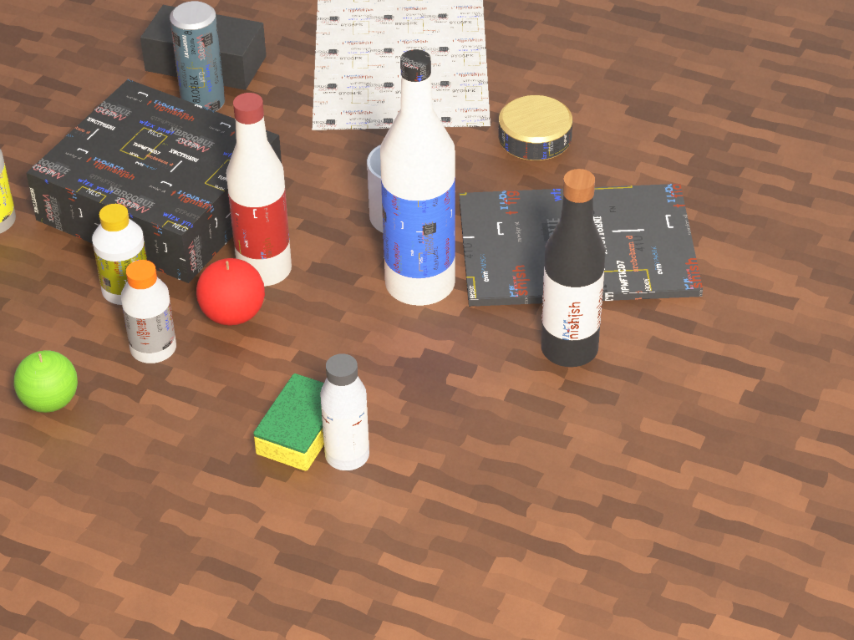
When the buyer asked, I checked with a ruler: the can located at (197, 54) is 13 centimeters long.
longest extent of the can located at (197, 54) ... 13 centimeters.
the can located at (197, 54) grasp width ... 5 centimeters.
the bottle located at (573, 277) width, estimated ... 6 centimeters.
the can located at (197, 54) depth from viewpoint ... 230 centimeters.
